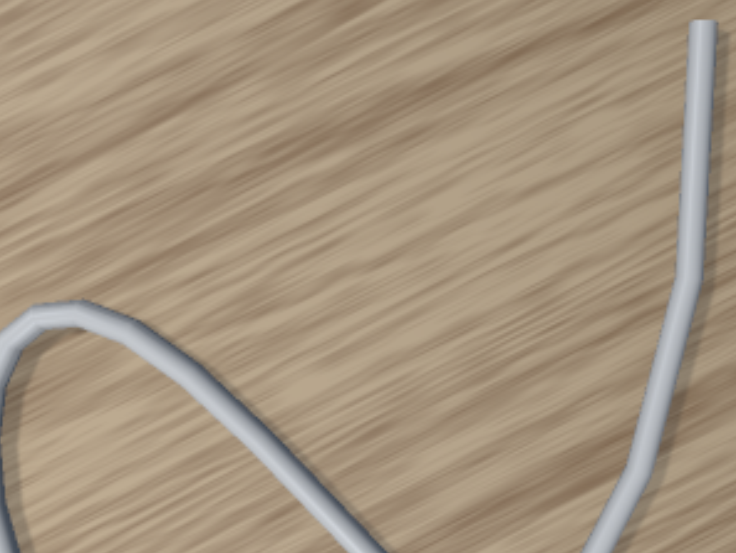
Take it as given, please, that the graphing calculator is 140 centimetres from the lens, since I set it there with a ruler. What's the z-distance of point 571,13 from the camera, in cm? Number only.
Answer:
17.5
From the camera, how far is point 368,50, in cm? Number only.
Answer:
18
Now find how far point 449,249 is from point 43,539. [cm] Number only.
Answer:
10.5
